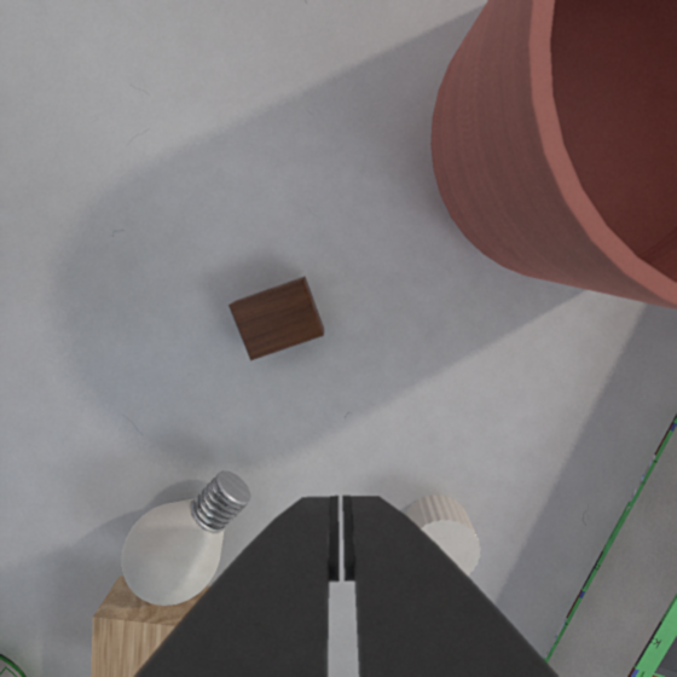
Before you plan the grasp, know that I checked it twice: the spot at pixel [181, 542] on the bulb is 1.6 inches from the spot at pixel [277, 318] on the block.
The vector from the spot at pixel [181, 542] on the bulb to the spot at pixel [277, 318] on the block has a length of 1.6 inches.
